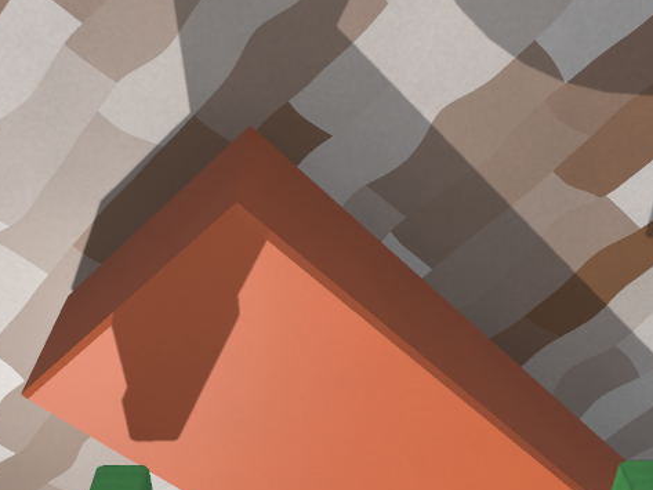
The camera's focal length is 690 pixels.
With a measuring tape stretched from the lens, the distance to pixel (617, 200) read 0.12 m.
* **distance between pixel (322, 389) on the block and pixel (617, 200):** 0.061 m
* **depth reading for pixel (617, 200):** 0.12 m
